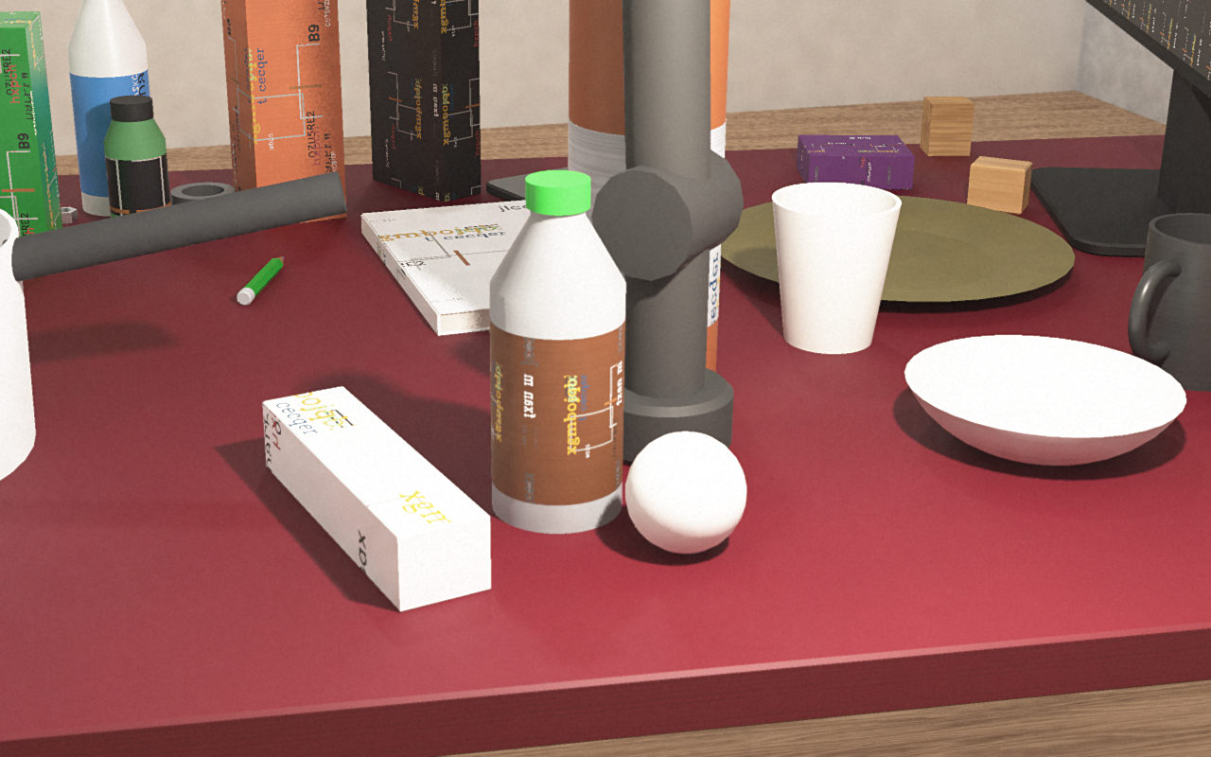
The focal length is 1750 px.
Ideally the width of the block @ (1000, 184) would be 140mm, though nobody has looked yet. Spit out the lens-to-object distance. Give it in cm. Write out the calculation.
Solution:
True size ≈ 4.7 cm
Opposite edges: (968, 181), (1029, 188)
Size in pixels = √((1029 − 968)² + (188 − 181)²) = 61 px
Distance = focal length × true size / size in pixels = 1750 × 4.7 / 61 = 134.8 cm
